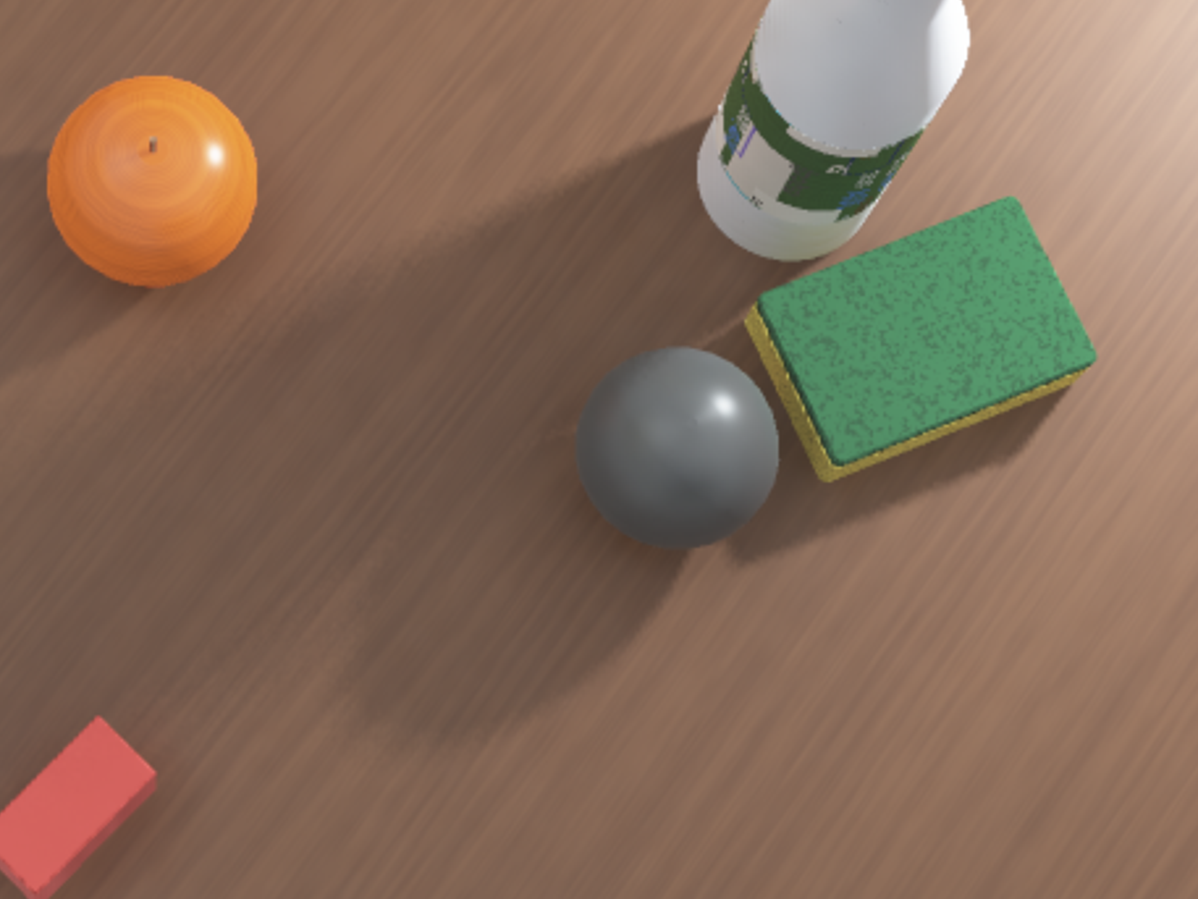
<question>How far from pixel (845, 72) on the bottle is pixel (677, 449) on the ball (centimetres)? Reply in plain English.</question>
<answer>roughly 13.6 cm</answer>
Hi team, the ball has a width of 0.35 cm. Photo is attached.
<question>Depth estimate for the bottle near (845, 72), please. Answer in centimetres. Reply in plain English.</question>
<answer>Close to 102.1 cm.</answer>
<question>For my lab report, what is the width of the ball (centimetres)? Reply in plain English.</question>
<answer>About 6.1 cm, going by the photo. Is 0.35 cm a typo?</answer>
